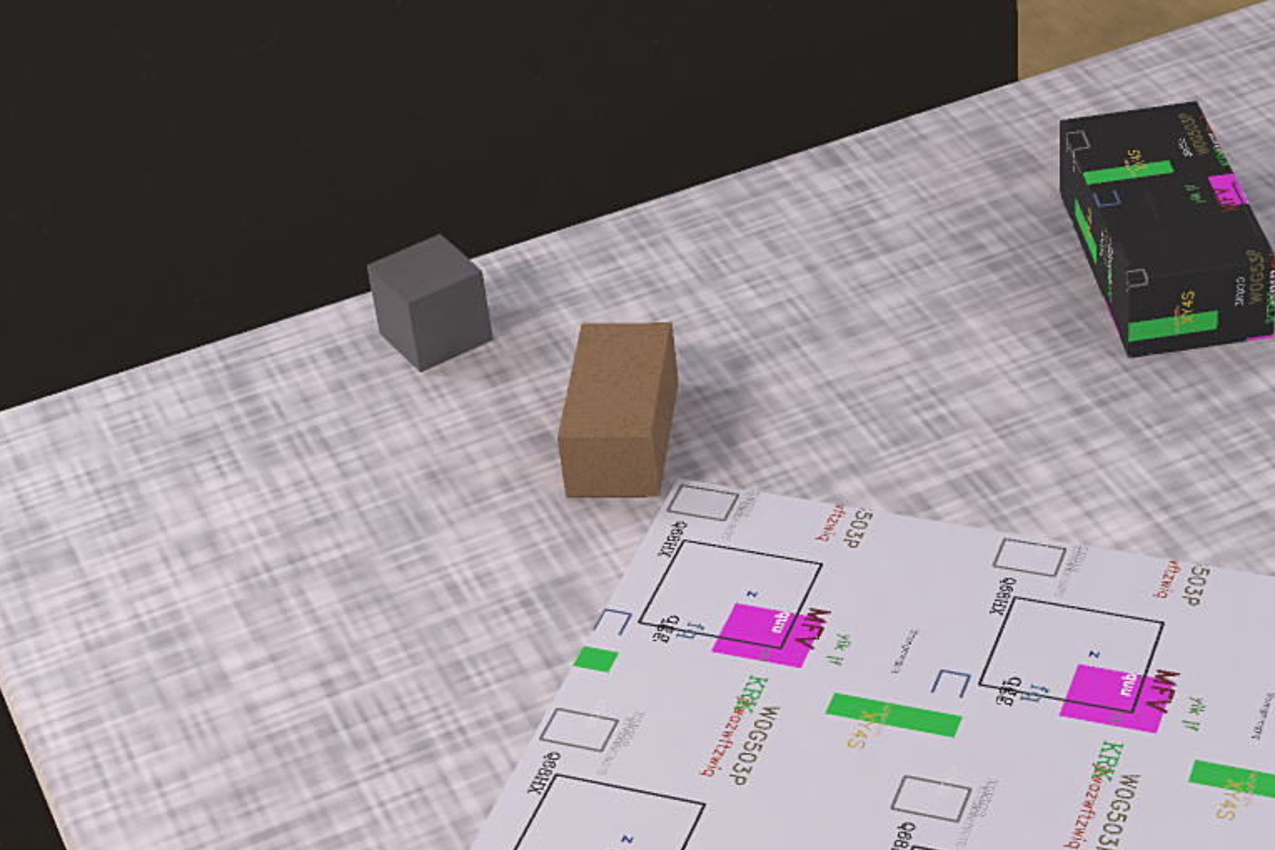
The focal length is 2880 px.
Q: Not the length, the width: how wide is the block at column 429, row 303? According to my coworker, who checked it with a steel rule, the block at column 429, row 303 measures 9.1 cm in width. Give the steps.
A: Actual size = 9.1 cm, as given
No estimate is needed, so the answer is 9.1 cm.
